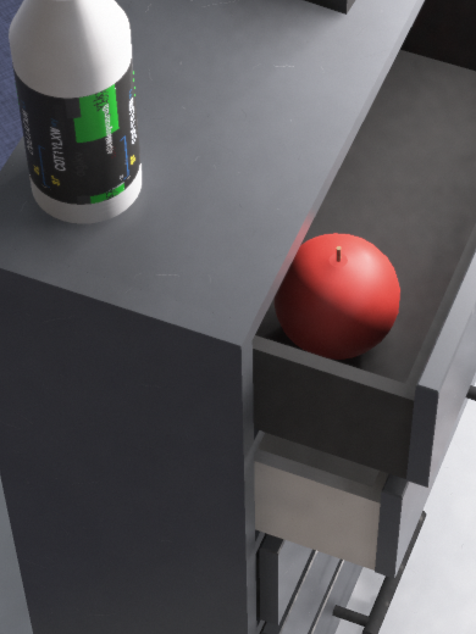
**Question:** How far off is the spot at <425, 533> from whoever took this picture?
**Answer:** The distance from the camera to the spot at <425, 533> is 148.9 centimeters.

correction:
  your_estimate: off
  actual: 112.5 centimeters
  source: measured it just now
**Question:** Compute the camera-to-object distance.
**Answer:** The distance from the camera to the spot at <425, 533> is 112.5 centimeters.

